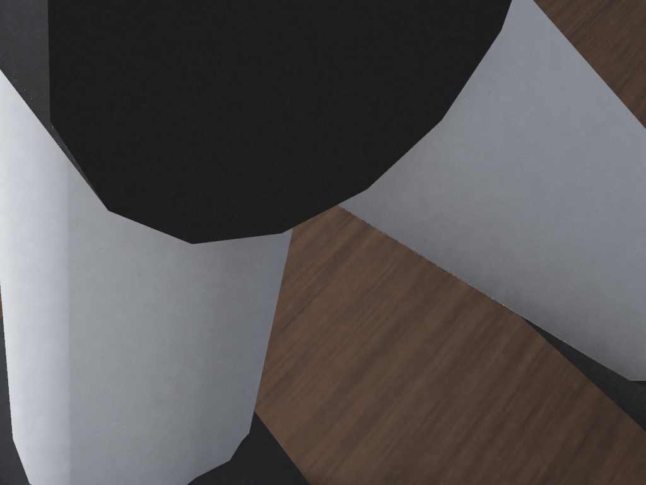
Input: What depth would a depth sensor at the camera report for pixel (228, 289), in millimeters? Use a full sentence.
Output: Relative to the camera, pixel (228, 289) sits at a depth of 212 mm.
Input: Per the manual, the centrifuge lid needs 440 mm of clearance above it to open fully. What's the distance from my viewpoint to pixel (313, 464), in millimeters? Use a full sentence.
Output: Seen from the camera, pixel (313, 464) lies at a depth of 436 mm.
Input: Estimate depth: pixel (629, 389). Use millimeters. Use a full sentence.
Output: Relative to the camera, pixel (629, 389) sits at a depth of 360 mm.
